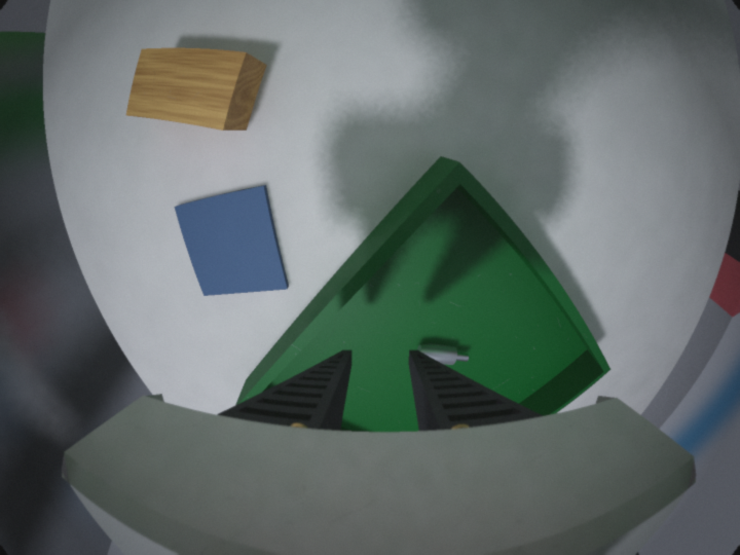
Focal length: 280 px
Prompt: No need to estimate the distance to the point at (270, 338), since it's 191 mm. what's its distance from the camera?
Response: It's 191 mm.

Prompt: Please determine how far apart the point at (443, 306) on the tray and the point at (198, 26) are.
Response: Straight line: 228 mm.

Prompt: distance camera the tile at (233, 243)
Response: The depth is 152 mm.

